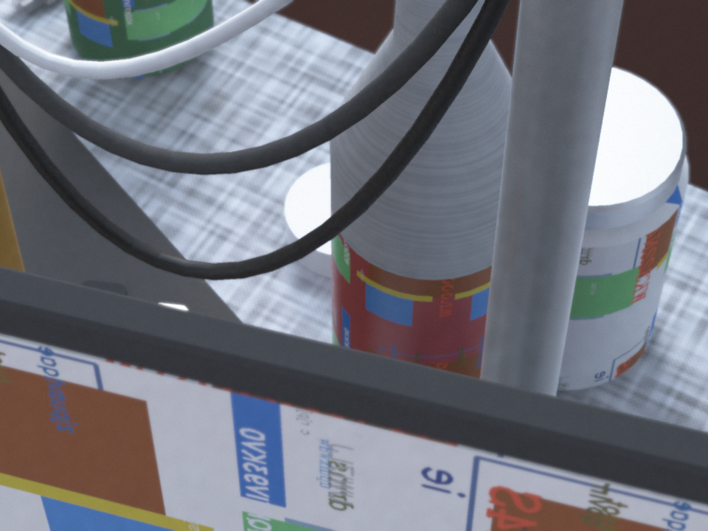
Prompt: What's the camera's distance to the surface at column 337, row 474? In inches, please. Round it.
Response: 12

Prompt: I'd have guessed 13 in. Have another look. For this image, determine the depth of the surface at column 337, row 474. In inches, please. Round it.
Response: 12

